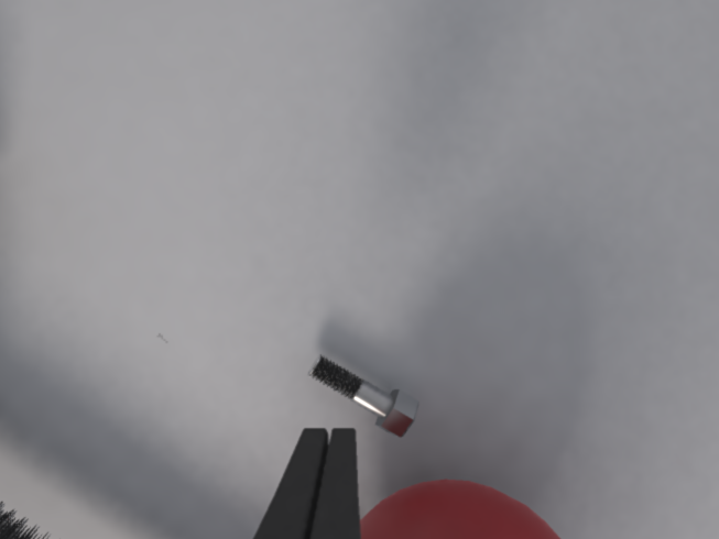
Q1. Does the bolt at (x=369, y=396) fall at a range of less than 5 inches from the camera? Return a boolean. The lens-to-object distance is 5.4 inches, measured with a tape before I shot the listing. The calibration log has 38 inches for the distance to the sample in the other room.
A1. false

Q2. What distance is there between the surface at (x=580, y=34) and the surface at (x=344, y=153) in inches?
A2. 2.4 inches

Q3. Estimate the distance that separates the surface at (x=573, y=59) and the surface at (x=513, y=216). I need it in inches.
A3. 1.5 inches

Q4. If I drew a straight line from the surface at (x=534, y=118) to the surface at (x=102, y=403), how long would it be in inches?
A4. 5.4 inches

